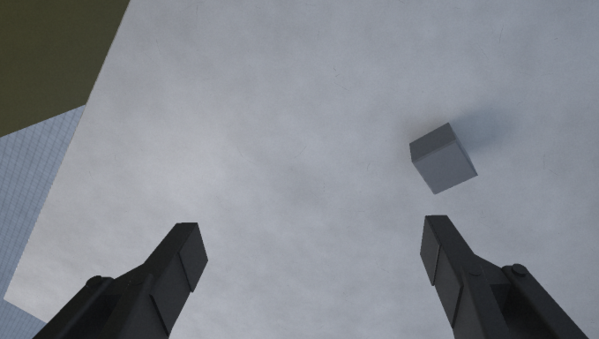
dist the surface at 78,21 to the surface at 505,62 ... 29.3 inches
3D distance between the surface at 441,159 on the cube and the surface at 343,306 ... 9.4 inches
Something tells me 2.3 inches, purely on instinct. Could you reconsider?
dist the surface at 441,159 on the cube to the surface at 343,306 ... 9.4 inches
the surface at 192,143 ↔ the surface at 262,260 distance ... 6 inches
